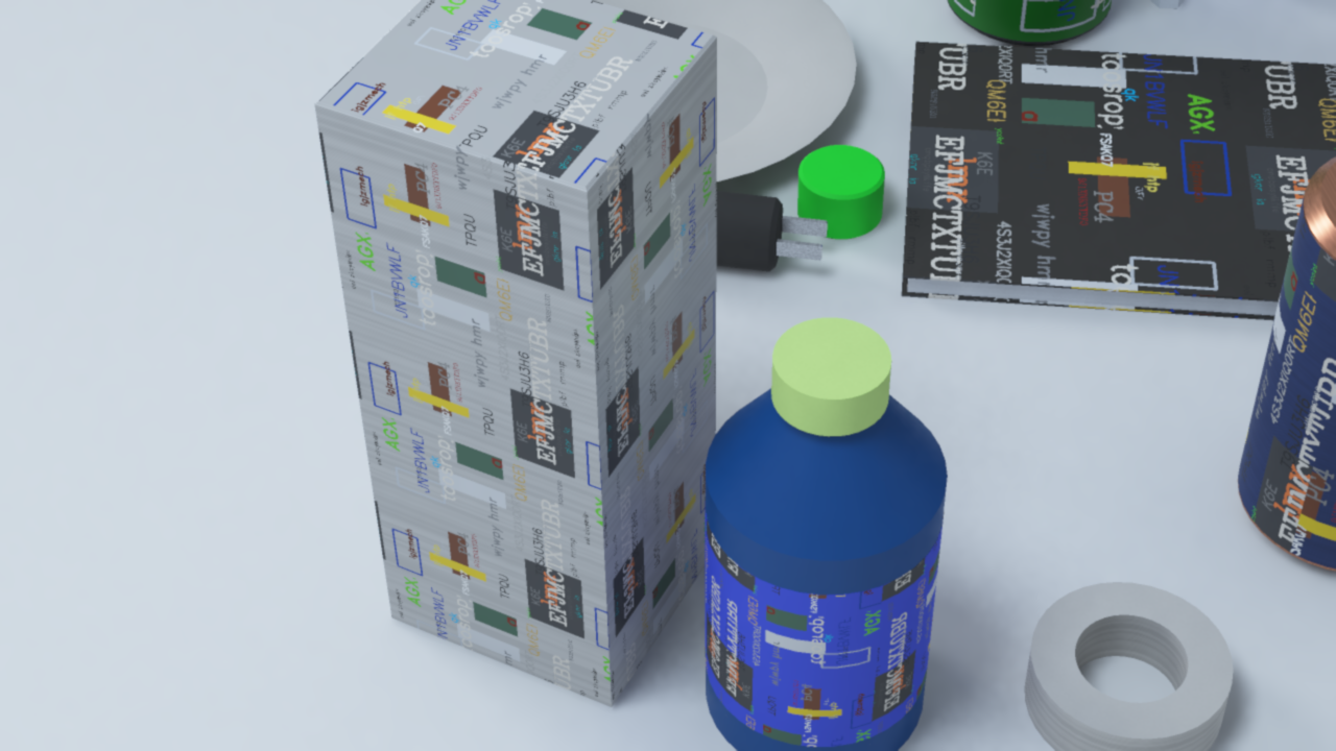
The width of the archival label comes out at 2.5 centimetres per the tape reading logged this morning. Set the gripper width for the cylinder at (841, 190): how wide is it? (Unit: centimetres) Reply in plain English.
Just about 3 centimetres.
